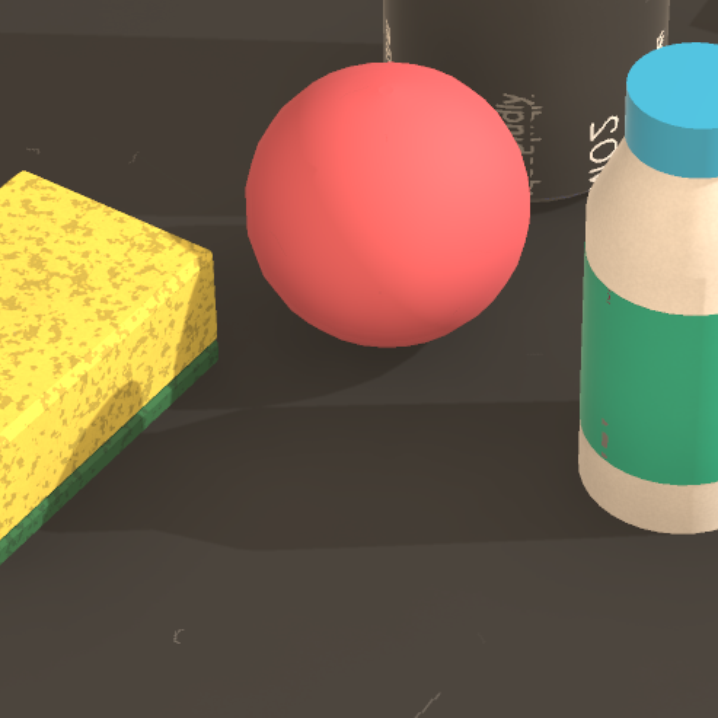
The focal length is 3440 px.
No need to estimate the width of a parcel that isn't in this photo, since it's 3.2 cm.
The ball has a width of 6.5 cm.
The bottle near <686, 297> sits 72.5 cm from the camera.
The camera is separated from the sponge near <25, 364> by 76.1 cm.
